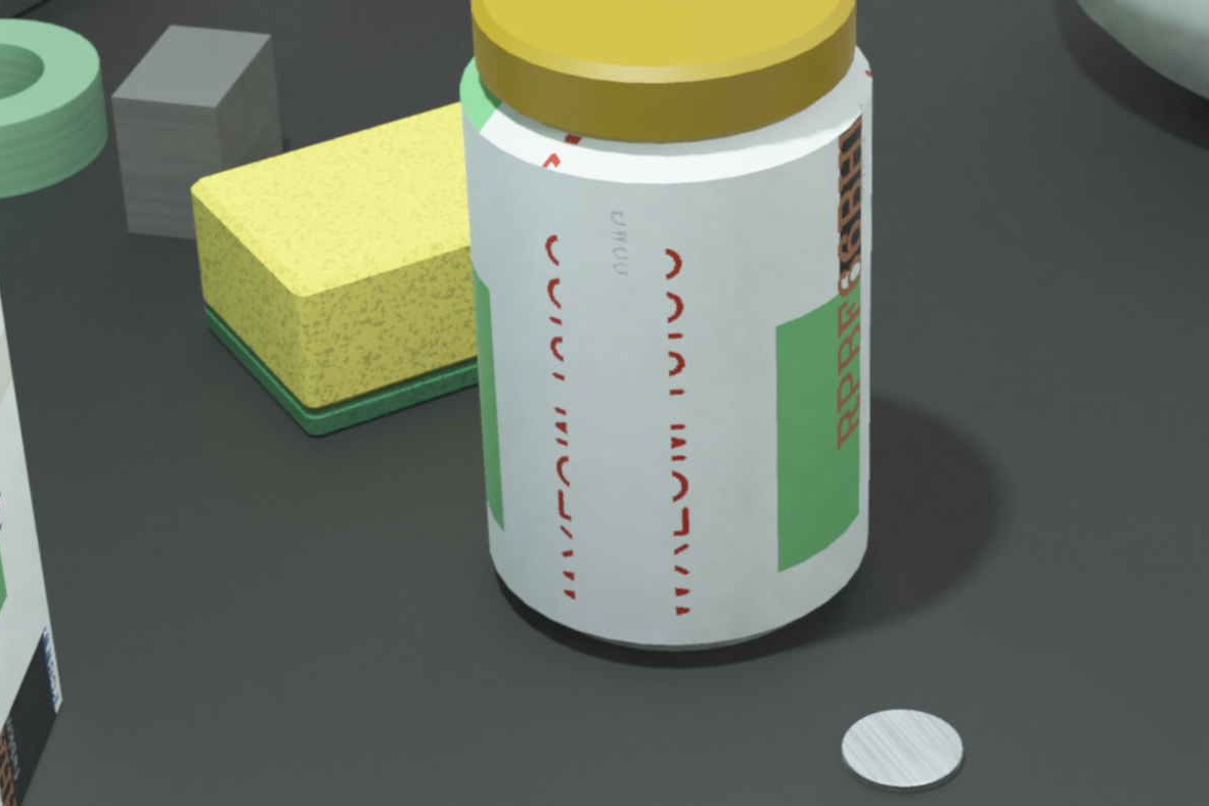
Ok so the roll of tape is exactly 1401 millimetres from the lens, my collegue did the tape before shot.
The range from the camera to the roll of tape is 1401 millimetres.
